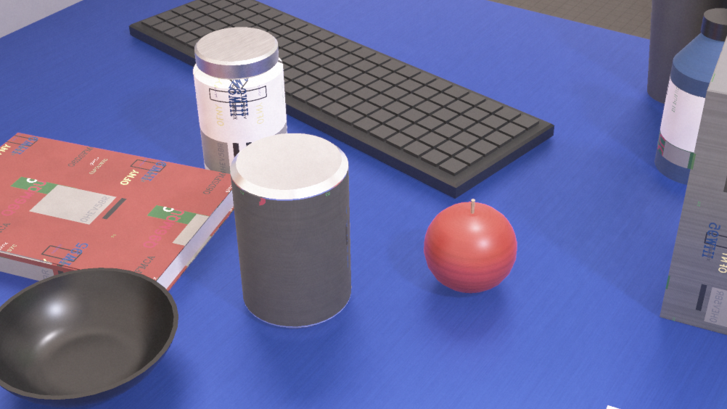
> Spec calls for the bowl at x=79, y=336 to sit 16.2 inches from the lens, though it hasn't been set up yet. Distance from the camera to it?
Roughly 25.5 inches
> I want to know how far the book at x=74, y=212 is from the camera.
Roughly 29 inches
